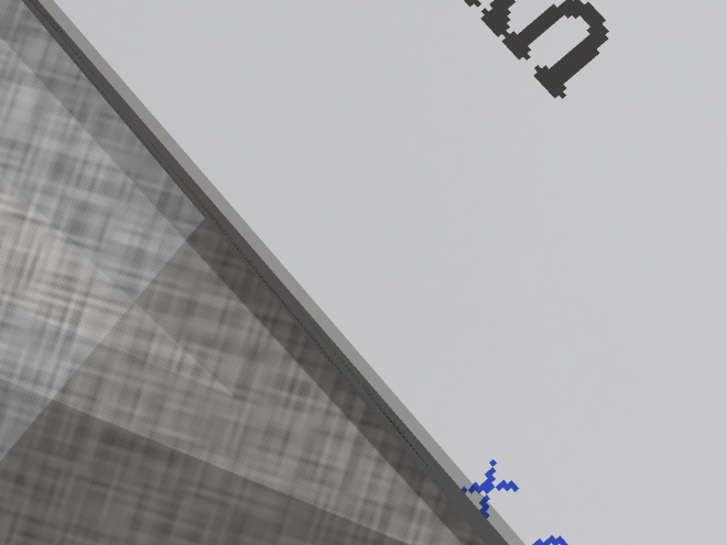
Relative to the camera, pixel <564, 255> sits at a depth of 146 millimetres.
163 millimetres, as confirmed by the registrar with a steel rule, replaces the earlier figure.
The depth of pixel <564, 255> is 163 millimetres.
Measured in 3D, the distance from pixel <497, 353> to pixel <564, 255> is 9 millimetres.
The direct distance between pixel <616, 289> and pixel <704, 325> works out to 7 millimetres.
